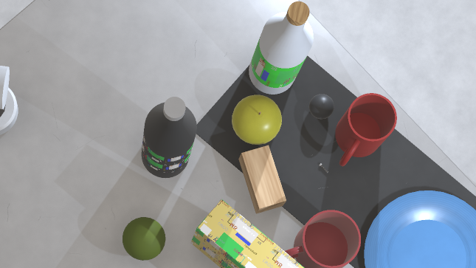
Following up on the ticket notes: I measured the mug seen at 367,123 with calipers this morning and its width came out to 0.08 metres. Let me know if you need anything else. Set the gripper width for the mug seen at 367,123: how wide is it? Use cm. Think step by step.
Real span = 8.0 cm (as stated)
So the width is 8.0 cm.
